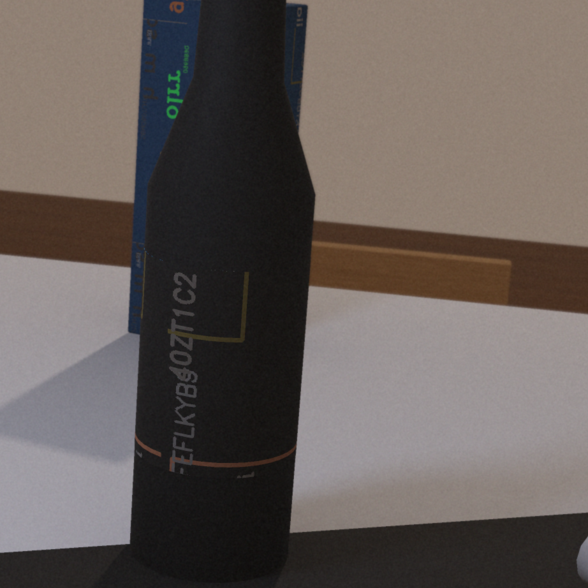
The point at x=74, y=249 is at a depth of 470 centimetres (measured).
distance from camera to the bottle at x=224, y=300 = 54 centimetres
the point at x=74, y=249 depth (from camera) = 470 centimetres
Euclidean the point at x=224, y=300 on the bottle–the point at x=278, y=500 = 9 centimetres
